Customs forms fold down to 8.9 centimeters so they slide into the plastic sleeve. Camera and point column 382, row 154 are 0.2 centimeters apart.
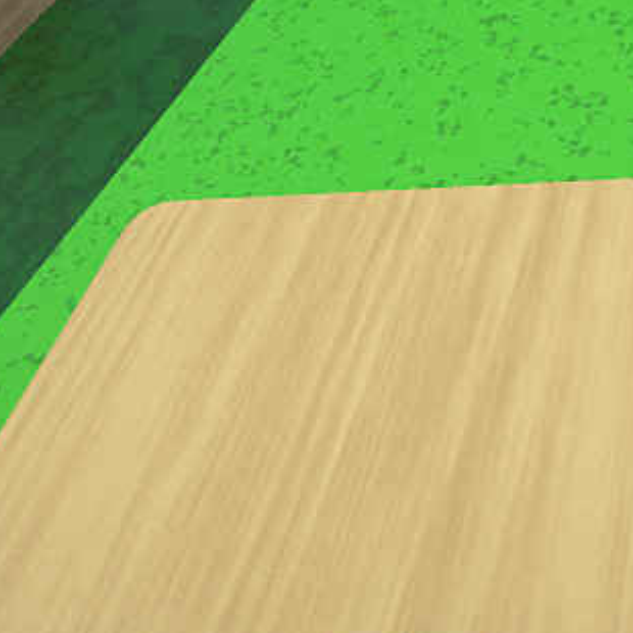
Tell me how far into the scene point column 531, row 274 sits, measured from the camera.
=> 26.5 centimeters
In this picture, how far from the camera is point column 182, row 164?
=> 37.7 centimeters
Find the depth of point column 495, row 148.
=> 31.2 centimeters
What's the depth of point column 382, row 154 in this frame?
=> 0.2 centimeters can't be right. It looks like about 33.3 centimeters.
